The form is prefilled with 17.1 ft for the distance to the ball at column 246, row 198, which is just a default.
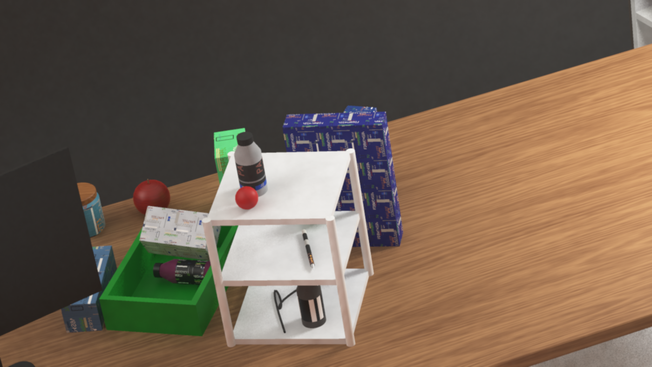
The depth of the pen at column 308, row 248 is 13.5 ft.
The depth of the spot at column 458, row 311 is 13.6 ft.
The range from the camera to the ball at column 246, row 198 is 13.1 ft.
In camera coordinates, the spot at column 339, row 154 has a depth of 13.5 ft.
